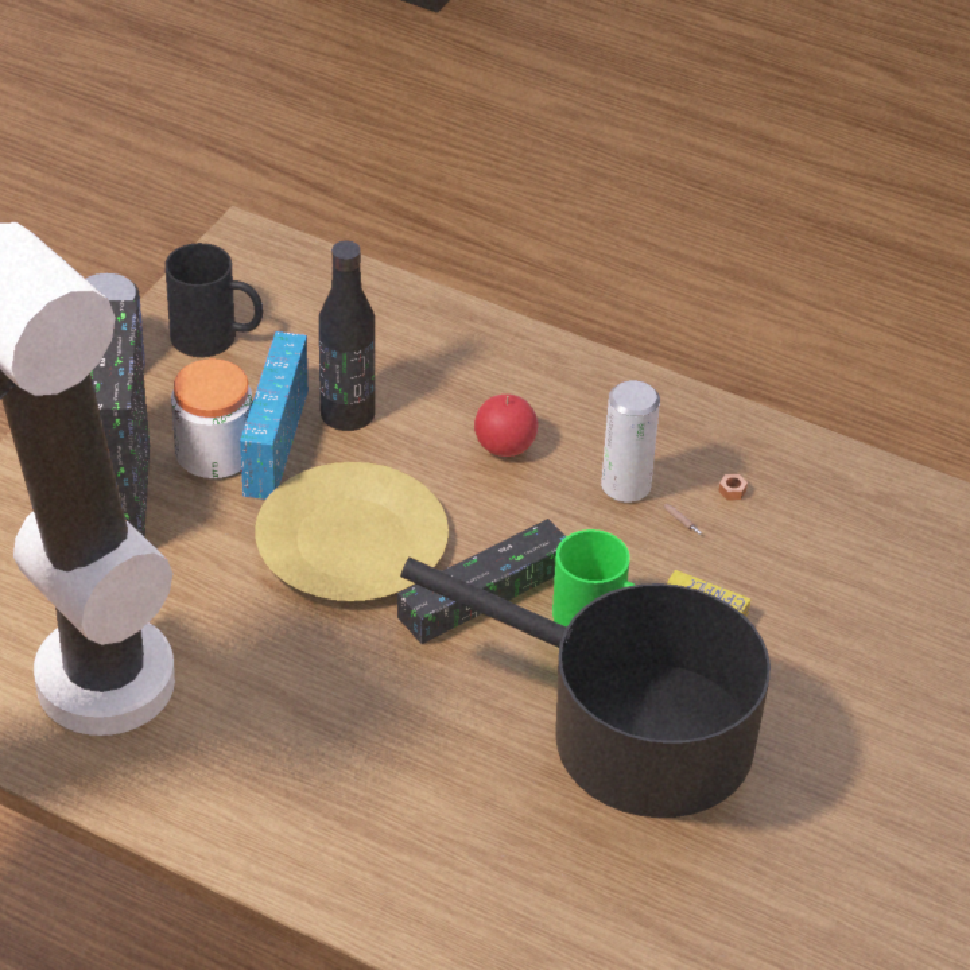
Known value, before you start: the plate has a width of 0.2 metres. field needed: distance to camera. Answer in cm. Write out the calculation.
True size ≈ 20.0 cm (your figure)
Opposite edges: (255, 531), (447, 531)
Size in pixels = 447 − 255 = 192 px
Focal length ≈ 2620 px
Distance = focal length × true size ÷ size in pixels = 2620 × 20.0 ÷ 192 = 272.9 cm
